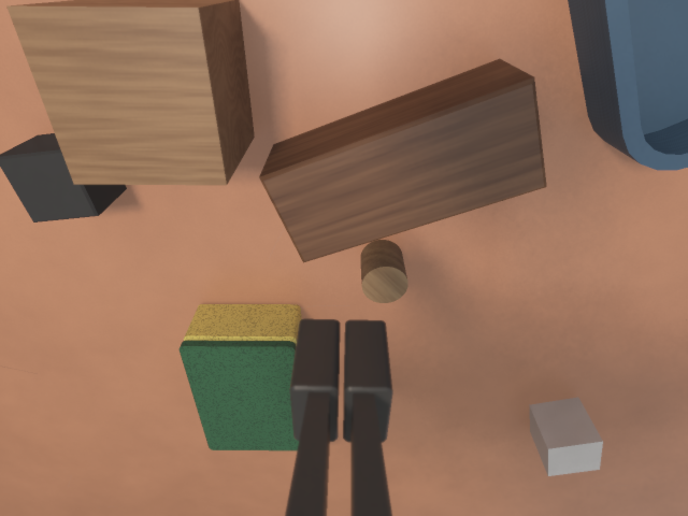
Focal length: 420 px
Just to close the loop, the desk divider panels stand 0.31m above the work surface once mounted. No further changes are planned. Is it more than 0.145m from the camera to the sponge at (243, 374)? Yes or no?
yes
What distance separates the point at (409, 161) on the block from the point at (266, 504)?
I'd say 0.335m.
